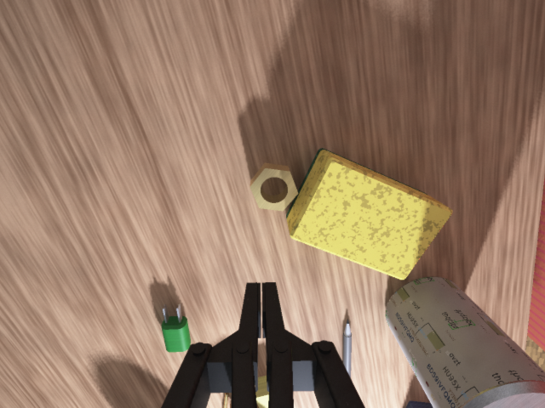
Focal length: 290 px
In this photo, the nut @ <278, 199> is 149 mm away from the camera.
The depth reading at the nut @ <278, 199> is 149 mm.
